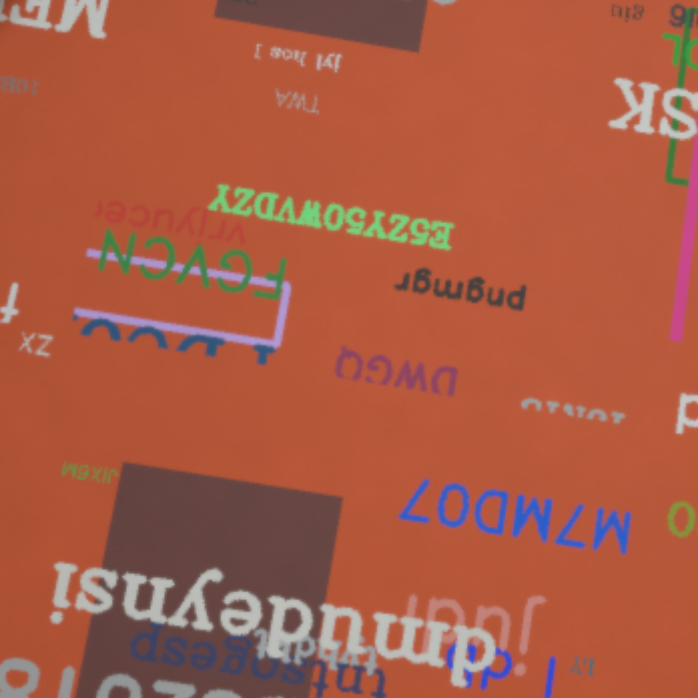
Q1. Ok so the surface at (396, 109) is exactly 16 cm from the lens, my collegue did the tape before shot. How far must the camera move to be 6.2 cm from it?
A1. 9.8 cm

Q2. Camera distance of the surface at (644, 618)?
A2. 14.6 cm

